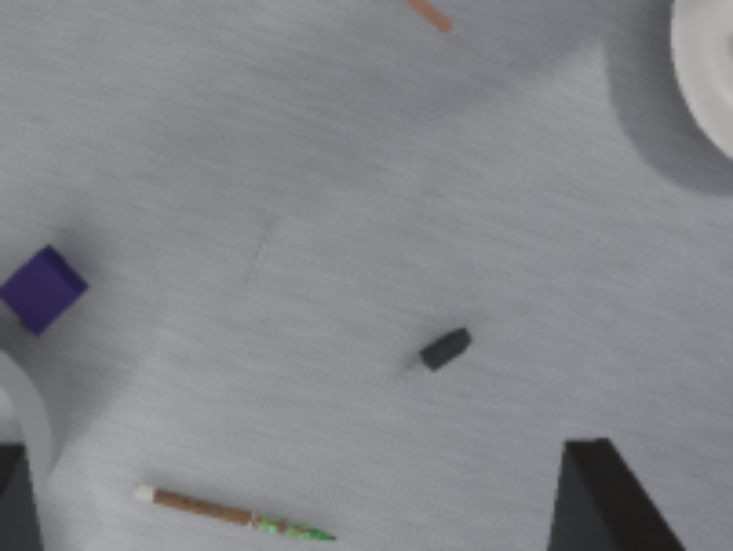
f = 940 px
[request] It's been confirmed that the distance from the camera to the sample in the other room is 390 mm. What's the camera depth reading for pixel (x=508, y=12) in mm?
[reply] 446 mm
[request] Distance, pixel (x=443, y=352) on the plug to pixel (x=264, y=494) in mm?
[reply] 116 mm
